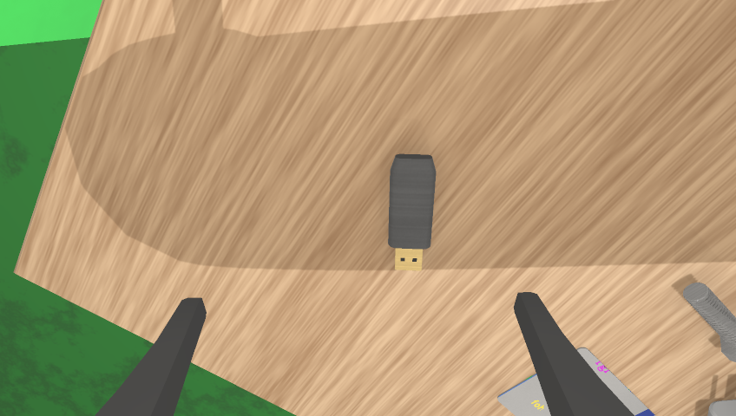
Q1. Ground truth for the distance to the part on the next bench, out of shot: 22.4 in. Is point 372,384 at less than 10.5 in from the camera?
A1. Yes

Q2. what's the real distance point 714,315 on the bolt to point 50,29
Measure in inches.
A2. 22.2 in

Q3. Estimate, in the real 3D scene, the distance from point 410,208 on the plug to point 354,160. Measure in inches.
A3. 1.2 in

